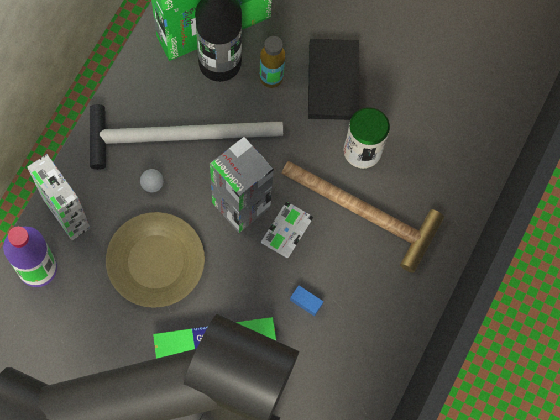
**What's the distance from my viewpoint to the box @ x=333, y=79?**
Approximately 2.1 metres.

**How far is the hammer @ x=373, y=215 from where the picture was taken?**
That's 2.02 metres.

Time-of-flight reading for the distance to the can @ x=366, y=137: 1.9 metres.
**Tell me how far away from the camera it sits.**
That's 1.9 metres.

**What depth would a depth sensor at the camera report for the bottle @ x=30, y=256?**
1.8 metres from the camera.

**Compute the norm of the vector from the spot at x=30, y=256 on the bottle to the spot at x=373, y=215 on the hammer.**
Straight line: 0.56 metres.

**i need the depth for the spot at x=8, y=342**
The camera is 1.9 metres from the spot at x=8, y=342.

